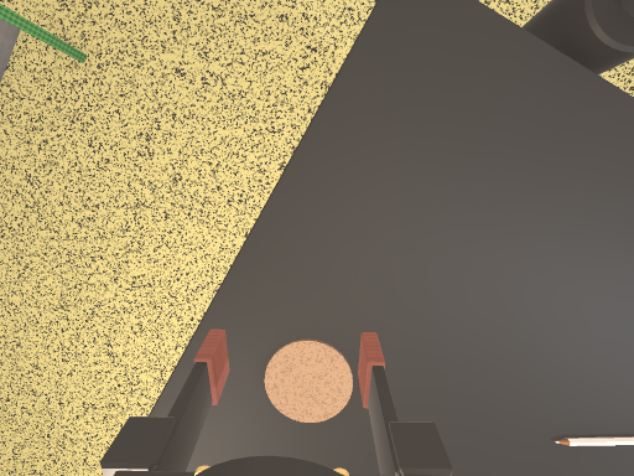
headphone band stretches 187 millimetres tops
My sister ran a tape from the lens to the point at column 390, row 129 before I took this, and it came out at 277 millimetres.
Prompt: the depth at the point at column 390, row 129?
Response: 277 millimetres.

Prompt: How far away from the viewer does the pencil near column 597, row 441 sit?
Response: 301 millimetres.

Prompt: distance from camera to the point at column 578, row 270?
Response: 286 millimetres.

